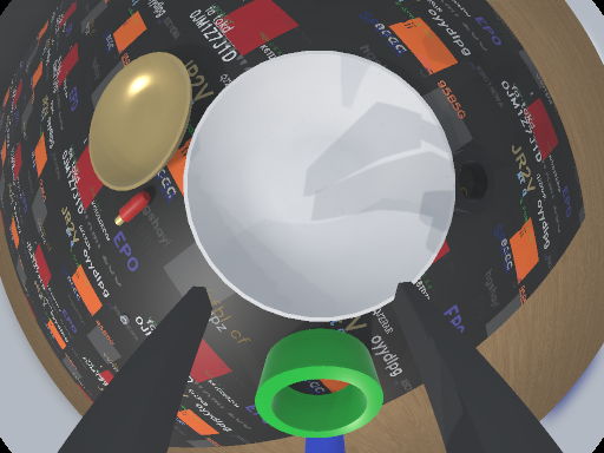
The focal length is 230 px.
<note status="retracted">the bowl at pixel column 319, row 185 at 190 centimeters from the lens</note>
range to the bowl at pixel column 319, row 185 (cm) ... 16.1
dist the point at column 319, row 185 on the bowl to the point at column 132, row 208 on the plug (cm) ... 15.8
